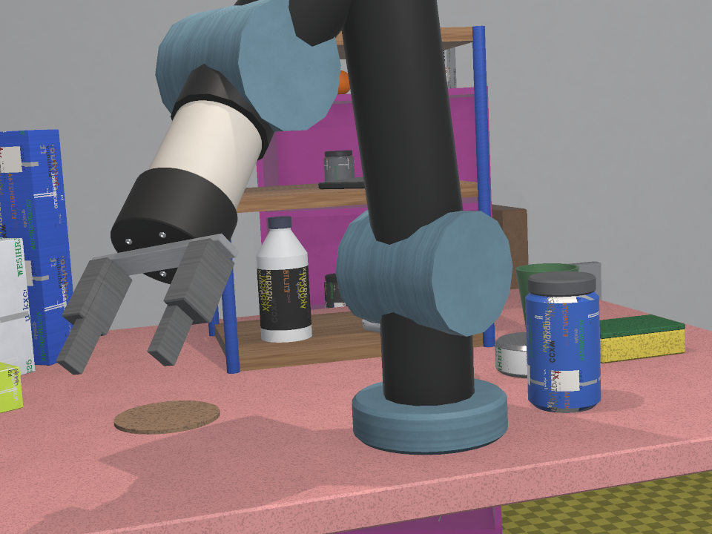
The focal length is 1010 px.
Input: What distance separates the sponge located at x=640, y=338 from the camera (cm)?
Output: The camera depth at the sponge located at x=640, y=338 is 112.5 cm.
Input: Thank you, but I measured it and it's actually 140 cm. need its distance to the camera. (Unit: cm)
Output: Along the camera's viewing axis, the sponge located at x=640, y=338 is 140 cm out.
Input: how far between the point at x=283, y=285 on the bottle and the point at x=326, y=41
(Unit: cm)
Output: Straight-line distance, the point at x=283, y=285 on the bottle to the point at x=326, y=41: 58.2 cm.
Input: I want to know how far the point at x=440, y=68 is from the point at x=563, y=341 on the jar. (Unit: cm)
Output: Measured point to point, the point at x=563, y=341 on the jar and the point at x=440, y=68 are 34.6 cm apart.
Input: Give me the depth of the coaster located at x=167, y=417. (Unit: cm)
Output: Along the camera's viewing axis, the coaster located at x=167, y=417 is 121.4 cm out.
